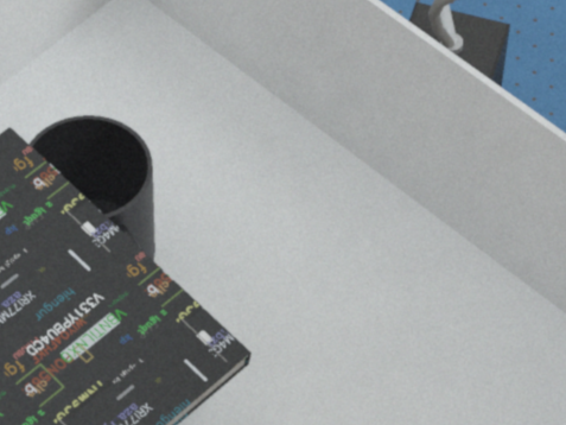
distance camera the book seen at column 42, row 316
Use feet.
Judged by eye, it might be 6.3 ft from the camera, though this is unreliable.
About 5.4 ft
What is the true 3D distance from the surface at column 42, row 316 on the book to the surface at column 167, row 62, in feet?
About 1.1 ft
